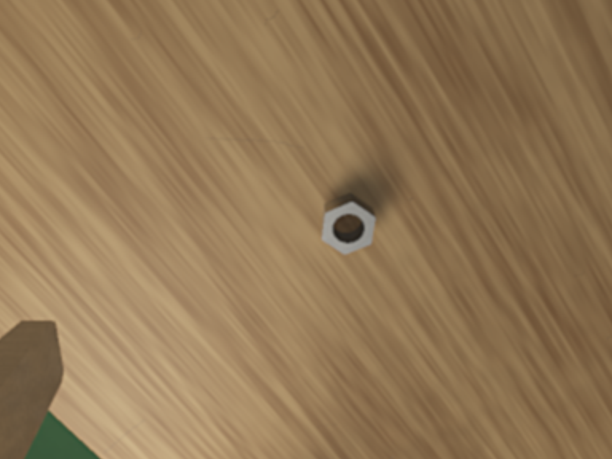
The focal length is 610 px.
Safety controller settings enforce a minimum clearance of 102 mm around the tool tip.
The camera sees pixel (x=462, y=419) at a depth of 287 mm.
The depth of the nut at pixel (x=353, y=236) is 242 mm.
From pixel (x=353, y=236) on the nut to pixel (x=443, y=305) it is 53 mm.
